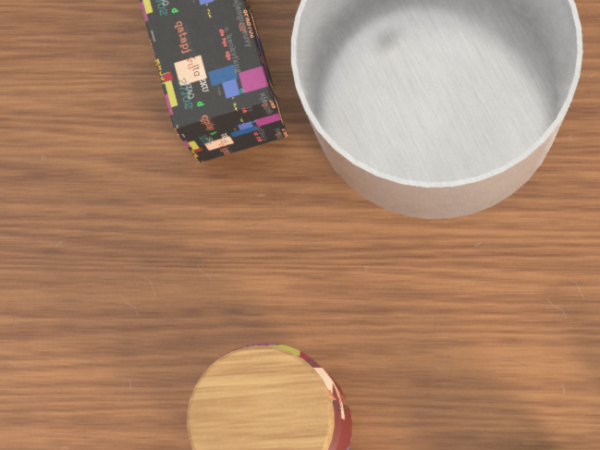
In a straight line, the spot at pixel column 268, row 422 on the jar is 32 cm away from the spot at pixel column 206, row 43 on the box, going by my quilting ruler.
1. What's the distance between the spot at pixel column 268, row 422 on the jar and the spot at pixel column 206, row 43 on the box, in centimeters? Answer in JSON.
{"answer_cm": 32}
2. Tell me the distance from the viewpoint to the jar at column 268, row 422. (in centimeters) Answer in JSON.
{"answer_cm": 86}
